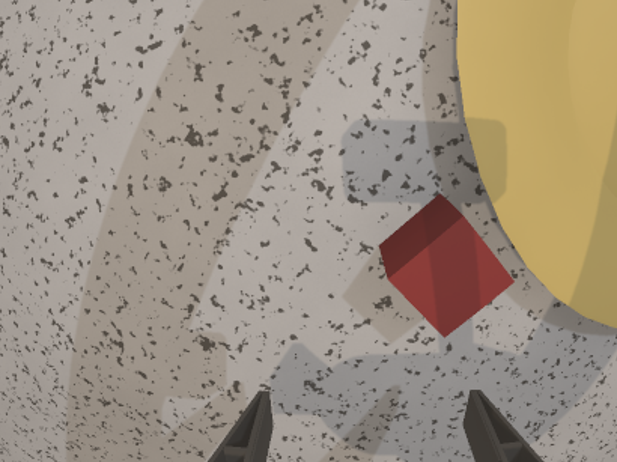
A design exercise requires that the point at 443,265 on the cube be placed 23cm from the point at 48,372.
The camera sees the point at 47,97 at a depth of 15cm.
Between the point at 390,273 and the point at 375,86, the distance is 6.7cm.
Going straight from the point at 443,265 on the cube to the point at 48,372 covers 21.9cm.
